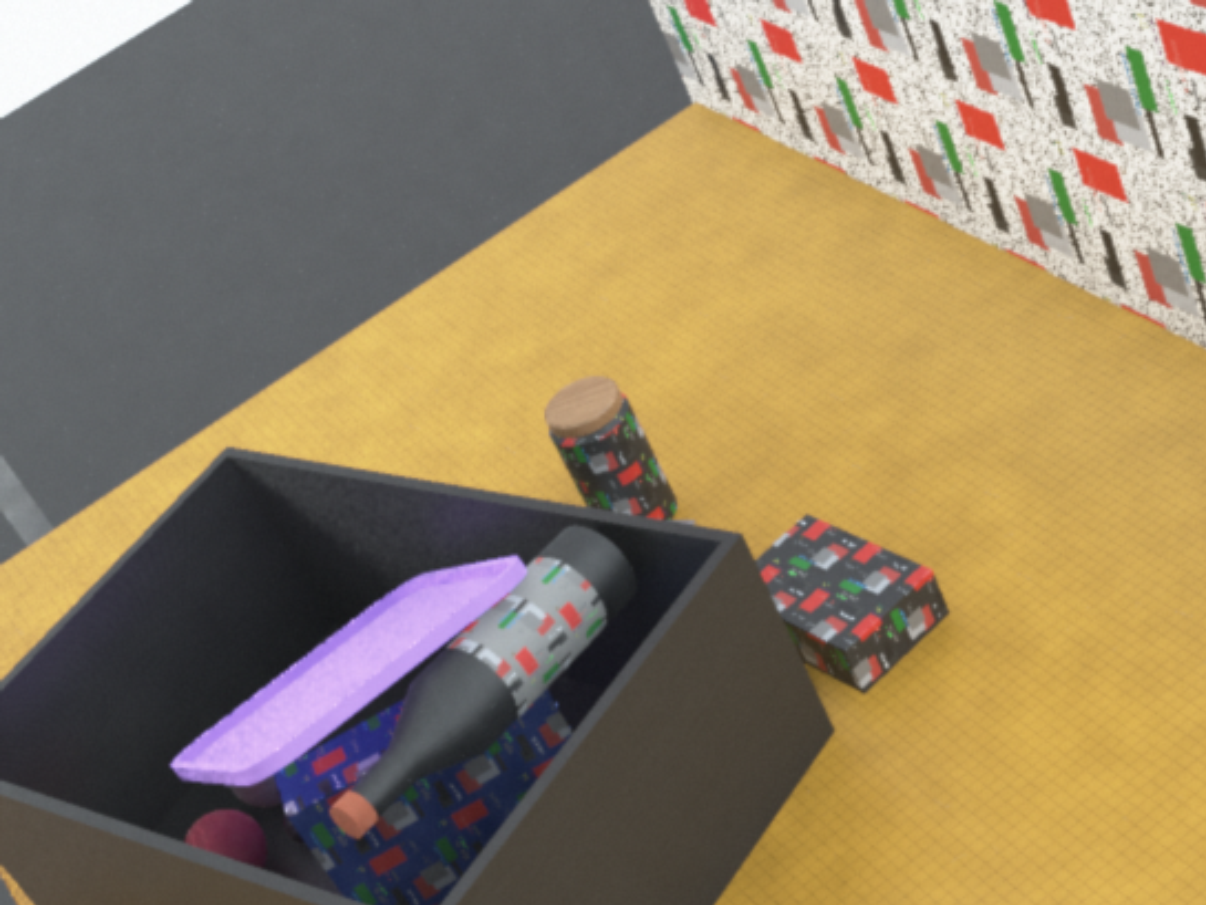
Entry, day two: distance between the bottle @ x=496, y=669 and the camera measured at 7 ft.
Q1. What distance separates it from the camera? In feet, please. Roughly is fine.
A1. The camera is 7 ft from the bottle @ x=496, y=669.

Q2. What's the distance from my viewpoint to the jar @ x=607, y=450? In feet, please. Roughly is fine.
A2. The depth is 8 ft.

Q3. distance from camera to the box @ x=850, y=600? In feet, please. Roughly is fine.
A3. 8 ft.

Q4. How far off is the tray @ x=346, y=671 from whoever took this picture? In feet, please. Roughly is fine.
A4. 8 ft.

